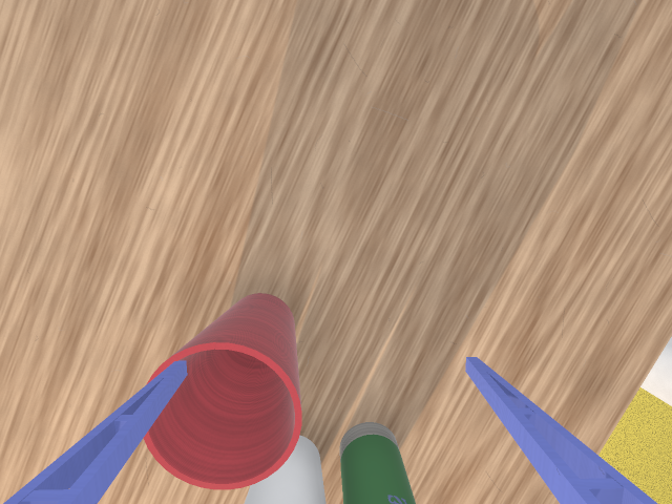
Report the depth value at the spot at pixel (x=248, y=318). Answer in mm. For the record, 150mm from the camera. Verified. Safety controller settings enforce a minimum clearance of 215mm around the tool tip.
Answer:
150mm
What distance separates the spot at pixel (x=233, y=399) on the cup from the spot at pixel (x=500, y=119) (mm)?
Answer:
roughly 187mm
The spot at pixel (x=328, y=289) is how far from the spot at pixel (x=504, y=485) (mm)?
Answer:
roughly 162mm
